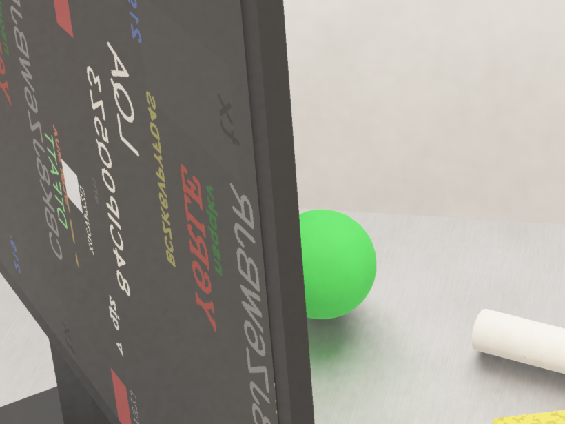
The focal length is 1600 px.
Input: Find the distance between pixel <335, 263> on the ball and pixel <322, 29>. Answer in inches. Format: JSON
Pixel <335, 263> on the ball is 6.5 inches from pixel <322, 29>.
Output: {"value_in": 6.5}
